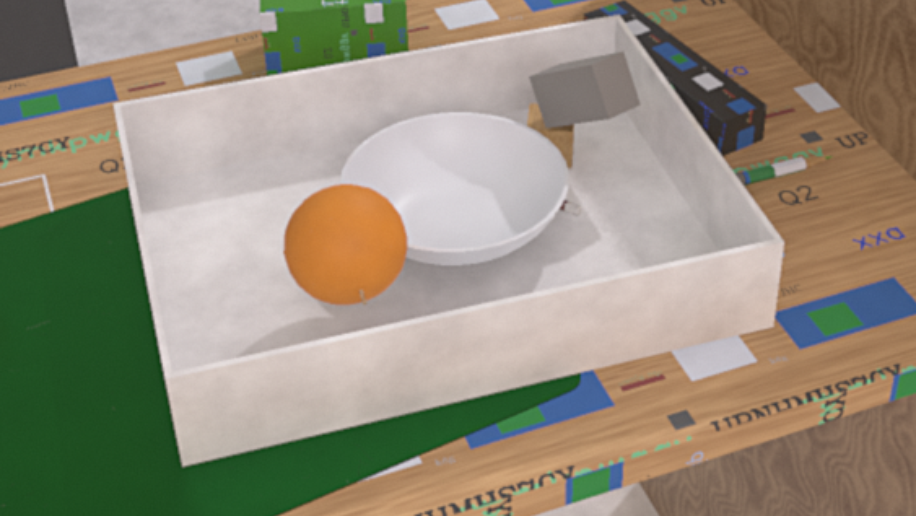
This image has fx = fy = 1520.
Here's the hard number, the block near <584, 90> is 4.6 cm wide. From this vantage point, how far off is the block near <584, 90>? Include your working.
True size = 4.6 cm, as given
Edges: (575, 60), (594, 121)
Size in pixels = √((594 − 575)² + (121 − 60)²) = 64 px
Depth = focal length × true size / size in pixels = 1520 × 4.6 / 64 = 109.2 cm
